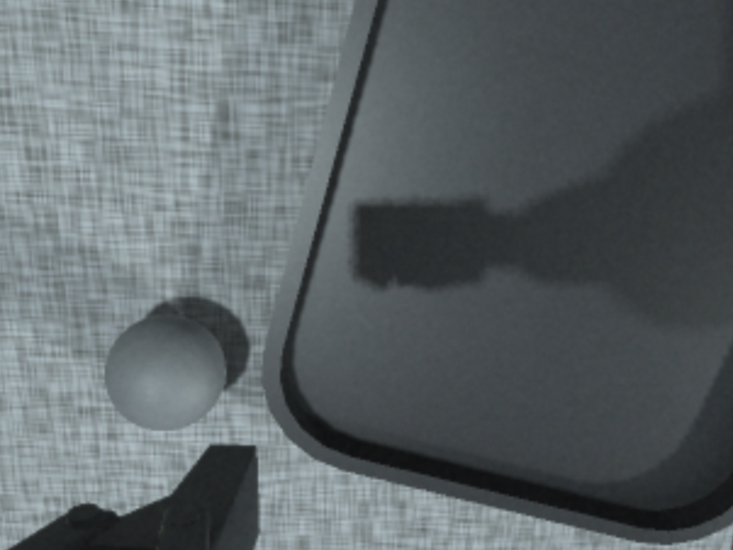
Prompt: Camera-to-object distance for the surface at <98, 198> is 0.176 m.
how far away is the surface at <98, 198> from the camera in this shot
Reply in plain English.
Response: The z-distance from the camera to the surface at <98, 198> is 0.176 m.

